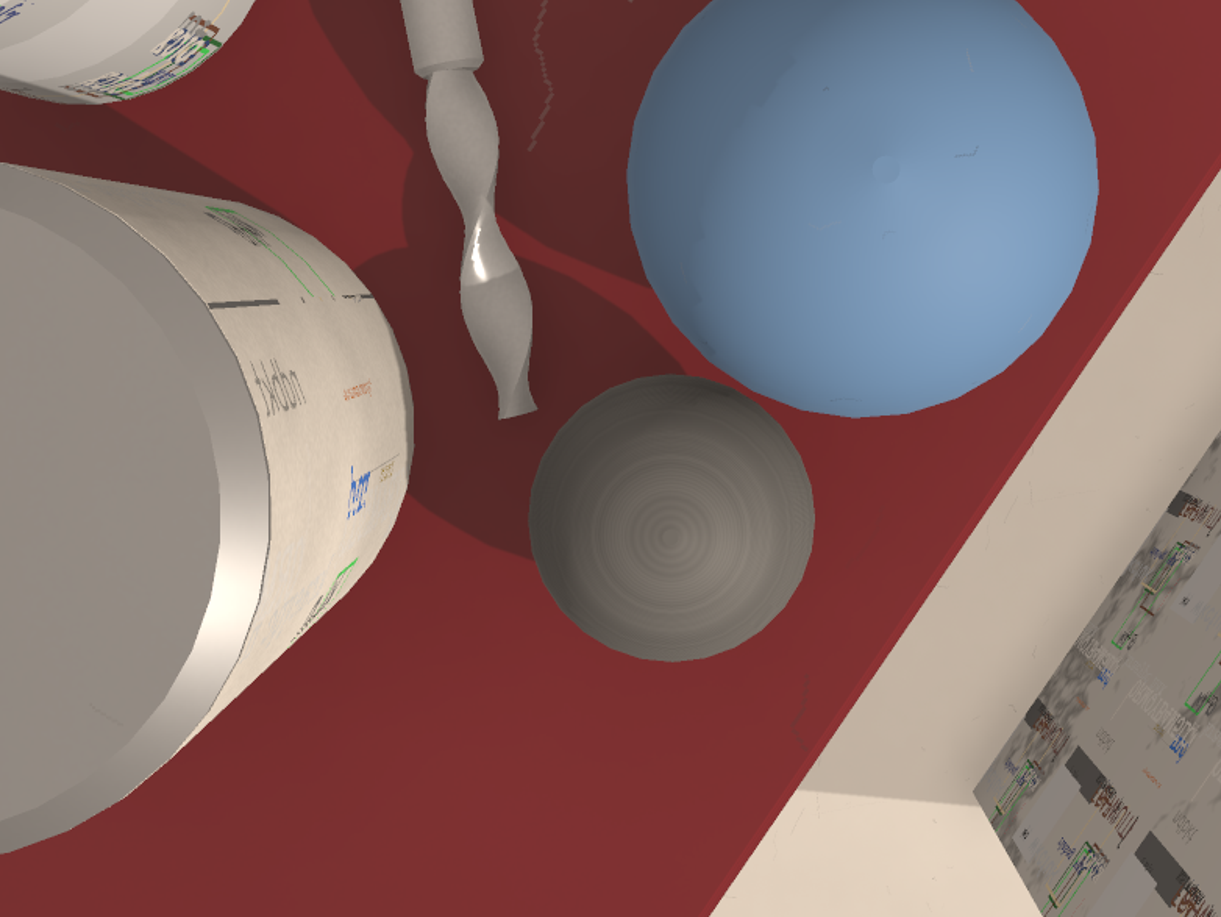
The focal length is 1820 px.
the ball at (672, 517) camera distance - 252 mm.
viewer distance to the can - 184 mm.
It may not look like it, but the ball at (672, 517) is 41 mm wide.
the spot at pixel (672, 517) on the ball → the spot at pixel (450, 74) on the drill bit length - 80 mm.
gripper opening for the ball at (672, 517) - 41 mm.
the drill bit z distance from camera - 282 mm.
